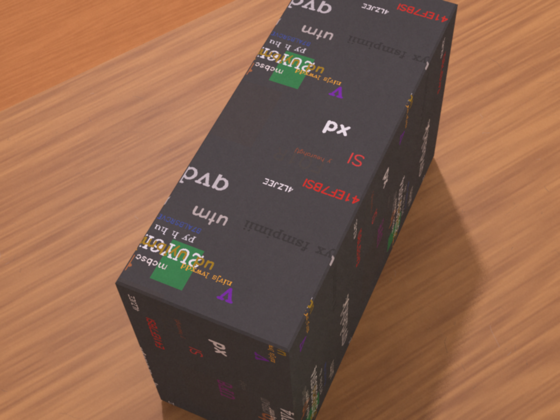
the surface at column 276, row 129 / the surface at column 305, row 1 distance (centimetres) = 6.4
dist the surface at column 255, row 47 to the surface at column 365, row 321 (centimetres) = 16.7
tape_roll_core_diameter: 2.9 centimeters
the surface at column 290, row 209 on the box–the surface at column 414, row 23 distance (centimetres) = 9.6
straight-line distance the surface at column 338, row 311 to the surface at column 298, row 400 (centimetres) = 3.6
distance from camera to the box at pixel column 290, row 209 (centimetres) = 30.4
